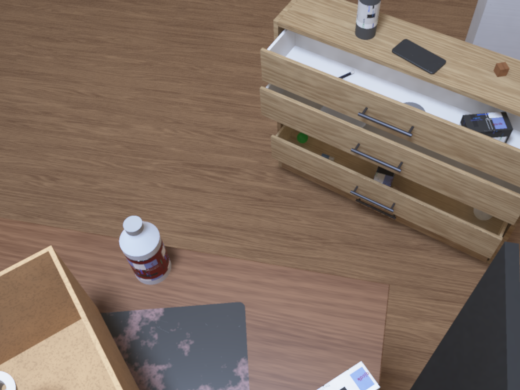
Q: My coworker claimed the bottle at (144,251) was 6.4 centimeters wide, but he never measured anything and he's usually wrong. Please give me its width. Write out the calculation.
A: Depth ≈ 91.0 cm
Edge pixels: (126, 258), (162, 240)
Apparent size = sqrt((162 - 126)^2 + (258 - 240)^2) = 40 px
Focal length ≈ 560 px
True size = depth * apparent size / focal length = 91.0 * 40 / 560 = 6.5 cm
